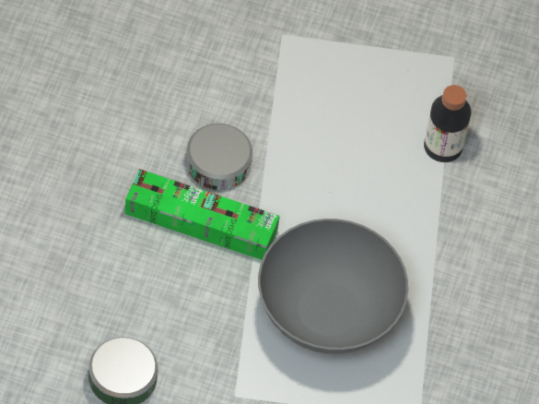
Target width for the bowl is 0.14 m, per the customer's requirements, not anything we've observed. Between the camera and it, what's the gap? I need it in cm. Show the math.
Actual size ≈ 18.7 cm
Edge pixels: (258, 286), (407, 286)
Apparent size = 407 - 258 = 149 px
Focal length ≈ 2990 px
Depth = focal length × actual size / apparent size = 2990 × 18.7 / 149 = 375.3 cm
